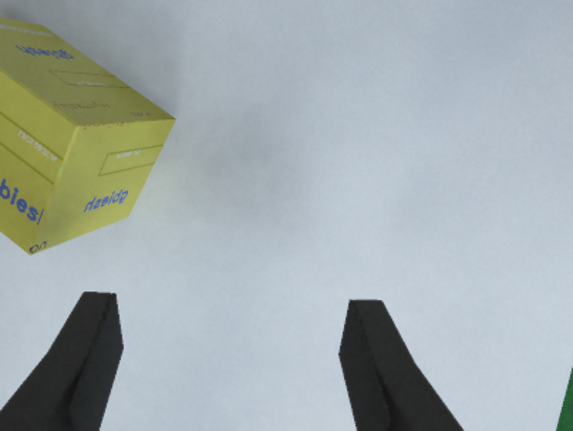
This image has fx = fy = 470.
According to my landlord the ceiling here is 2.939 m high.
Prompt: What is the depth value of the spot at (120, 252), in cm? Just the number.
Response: 22.2

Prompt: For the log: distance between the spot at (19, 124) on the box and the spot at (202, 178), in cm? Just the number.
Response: 7.8

